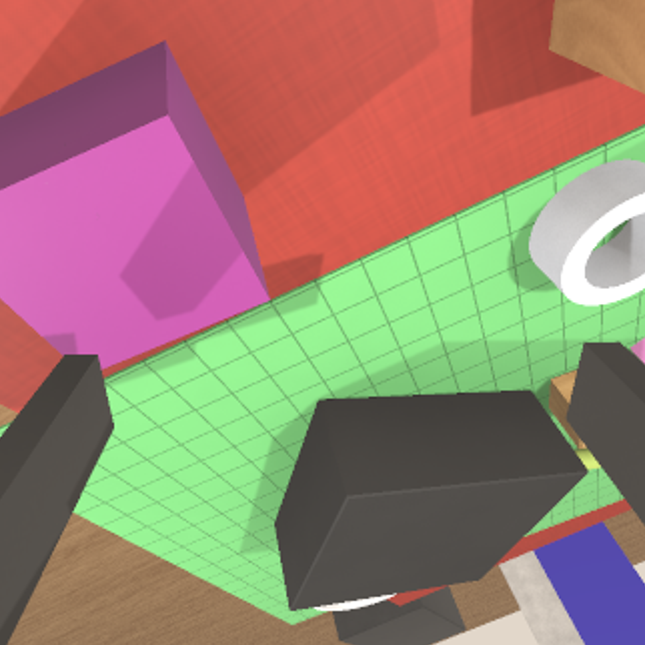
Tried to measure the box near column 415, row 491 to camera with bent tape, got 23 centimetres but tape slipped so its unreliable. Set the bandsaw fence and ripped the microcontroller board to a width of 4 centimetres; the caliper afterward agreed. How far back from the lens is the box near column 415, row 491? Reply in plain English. Along the camera's viewing axis, the box near column 415, row 491 is 19.8 centimetres out.
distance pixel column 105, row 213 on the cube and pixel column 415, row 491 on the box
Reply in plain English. The Euclidean distance from pixel column 105, row 213 on the cube to pixel column 415, row 491 on the box measures 15.9 centimetres.
